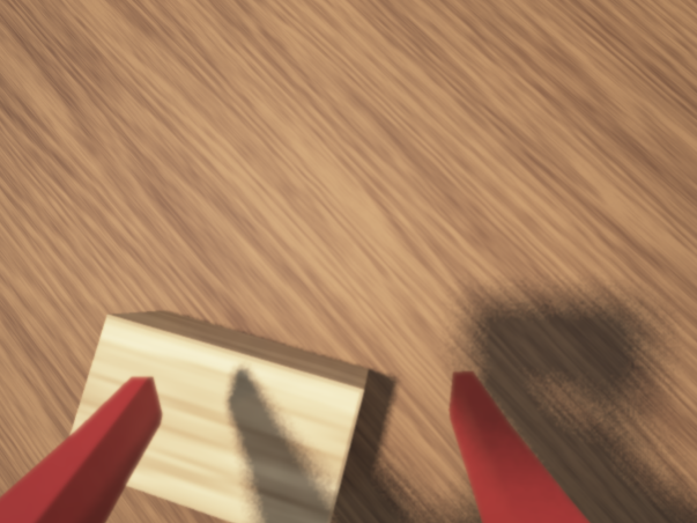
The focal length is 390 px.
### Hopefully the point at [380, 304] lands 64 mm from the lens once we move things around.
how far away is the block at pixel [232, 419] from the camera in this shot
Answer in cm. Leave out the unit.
10.4

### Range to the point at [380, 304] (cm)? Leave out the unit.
13.4

